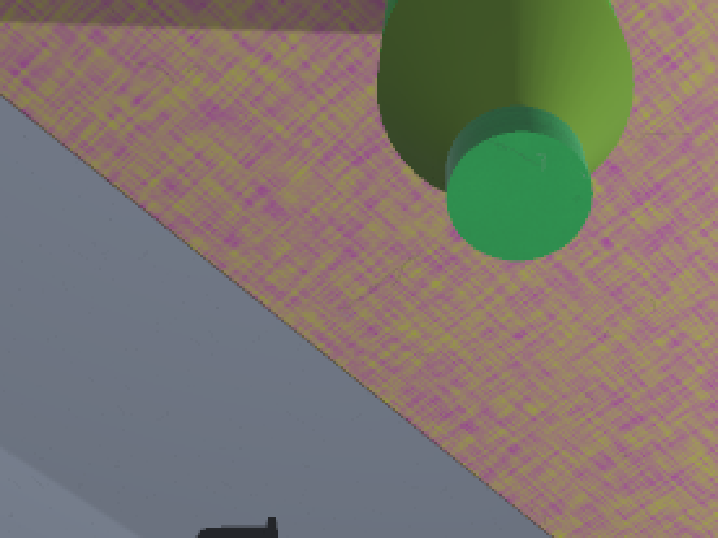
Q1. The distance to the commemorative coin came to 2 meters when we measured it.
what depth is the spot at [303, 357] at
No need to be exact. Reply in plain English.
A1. Close to 1.48 meters.

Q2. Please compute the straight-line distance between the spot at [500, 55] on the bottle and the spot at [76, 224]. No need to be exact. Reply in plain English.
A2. Roughly 1.21 meters.

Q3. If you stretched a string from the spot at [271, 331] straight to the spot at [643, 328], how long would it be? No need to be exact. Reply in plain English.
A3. Roughly 1.03 meters.

